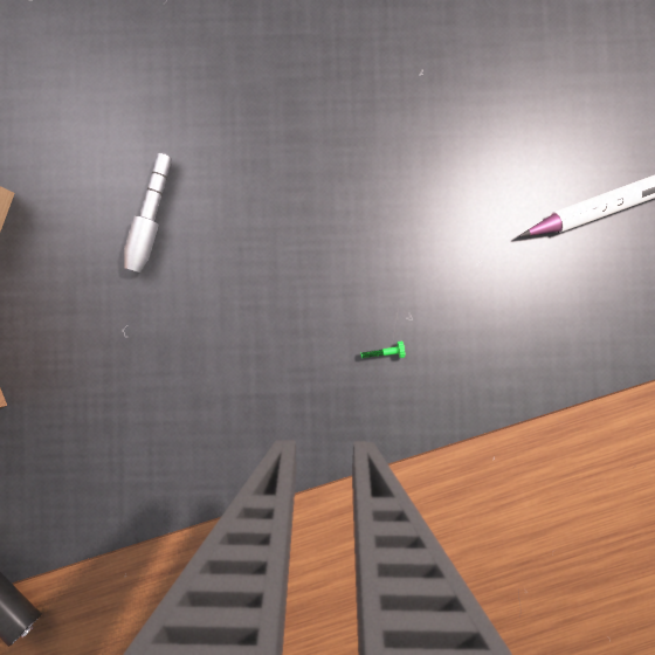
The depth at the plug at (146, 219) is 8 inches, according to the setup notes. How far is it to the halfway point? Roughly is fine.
4 inches
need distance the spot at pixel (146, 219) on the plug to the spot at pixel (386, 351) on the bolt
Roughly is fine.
roughly 5 inches
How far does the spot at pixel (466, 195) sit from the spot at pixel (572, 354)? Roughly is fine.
roughly 3 inches
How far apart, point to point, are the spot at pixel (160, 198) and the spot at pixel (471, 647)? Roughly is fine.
roughly 8 inches
